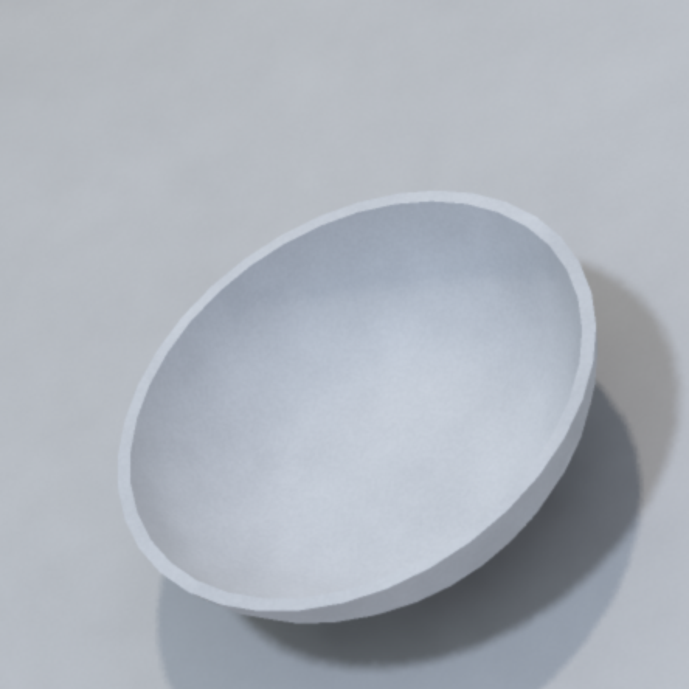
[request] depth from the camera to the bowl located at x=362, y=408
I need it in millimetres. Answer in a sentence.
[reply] The bowl located at x=362, y=408 has a depth from the camera of 706 mm.
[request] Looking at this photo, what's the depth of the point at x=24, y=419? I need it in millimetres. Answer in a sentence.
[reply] The point at x=24, y=419 is at a depth of 758 mm.
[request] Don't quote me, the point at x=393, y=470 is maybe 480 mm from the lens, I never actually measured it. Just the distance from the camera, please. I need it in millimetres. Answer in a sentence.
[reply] The range from the camera to the point at x=393, y=470 is 690 mm.
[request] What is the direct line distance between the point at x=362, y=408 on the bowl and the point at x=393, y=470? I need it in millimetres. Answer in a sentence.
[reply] Between the point at x=362, y=408 on the bowl and the point at x=393, y=470, the distance is 22 mm.
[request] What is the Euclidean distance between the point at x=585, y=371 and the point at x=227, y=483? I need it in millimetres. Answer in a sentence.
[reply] In the real scene, the point at x=585, y=371 and the point at x=227, y=483 are separated by 95 mm, point to point.
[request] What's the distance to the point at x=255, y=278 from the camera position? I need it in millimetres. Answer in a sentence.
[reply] The camera sees the point at x=255, y=278 at a depth of 710 mm.
